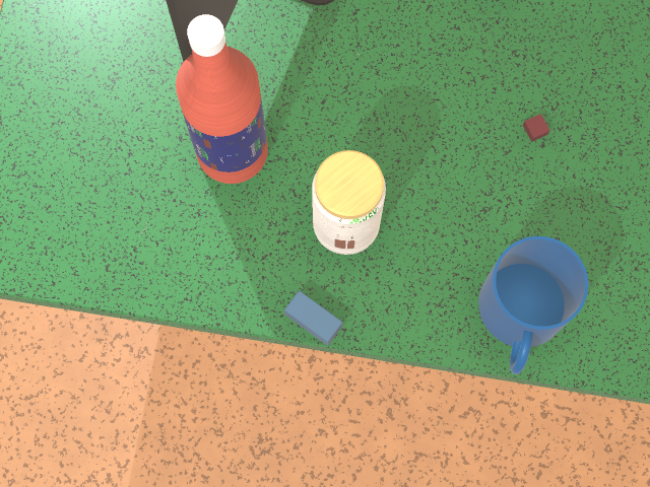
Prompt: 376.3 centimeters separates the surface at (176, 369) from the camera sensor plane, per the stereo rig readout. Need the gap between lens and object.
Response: 376.3 centimeters.

